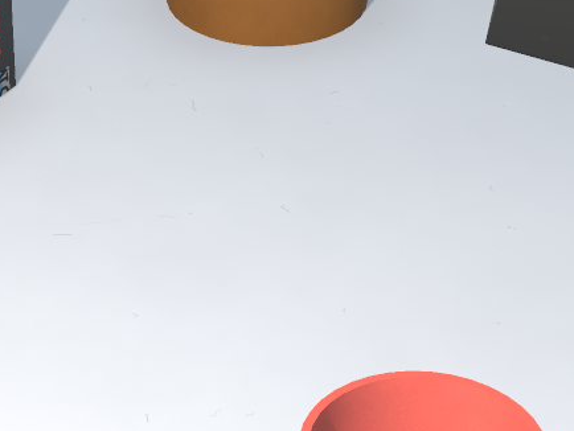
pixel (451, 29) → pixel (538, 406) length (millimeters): 281
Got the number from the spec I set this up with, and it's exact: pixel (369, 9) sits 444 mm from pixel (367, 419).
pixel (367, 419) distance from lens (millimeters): 796
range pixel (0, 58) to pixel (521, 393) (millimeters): 317
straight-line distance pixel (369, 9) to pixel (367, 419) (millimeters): 444
